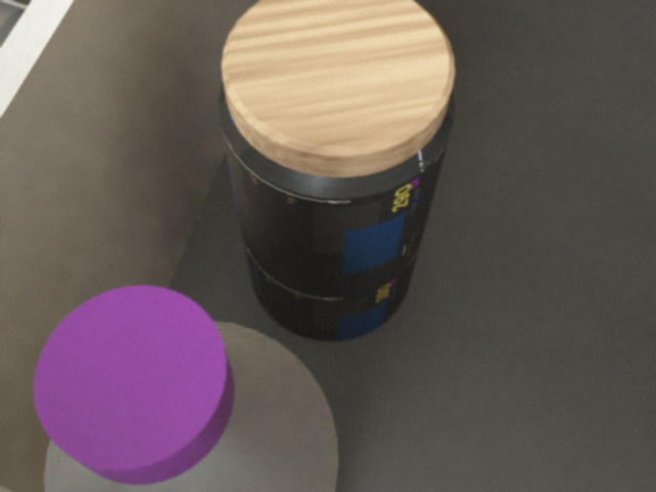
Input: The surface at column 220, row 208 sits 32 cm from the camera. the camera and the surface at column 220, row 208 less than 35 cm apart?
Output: yep
